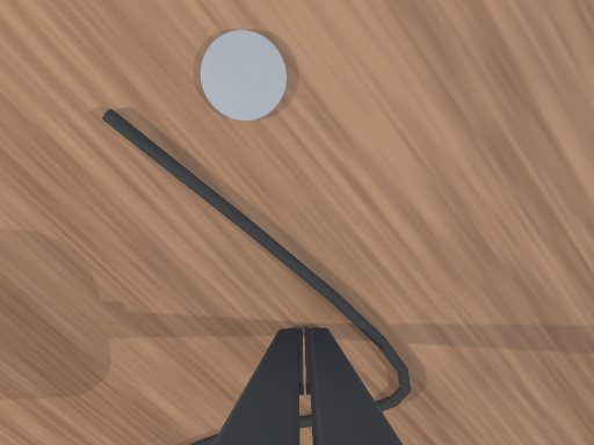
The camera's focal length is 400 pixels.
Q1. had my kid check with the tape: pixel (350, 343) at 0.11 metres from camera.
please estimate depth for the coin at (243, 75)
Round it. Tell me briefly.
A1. 0.08 metres.

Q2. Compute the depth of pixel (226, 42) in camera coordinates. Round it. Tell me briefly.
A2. 0.08 metres from the camera.

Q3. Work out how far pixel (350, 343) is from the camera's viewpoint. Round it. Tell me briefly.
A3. 0.11 metres.

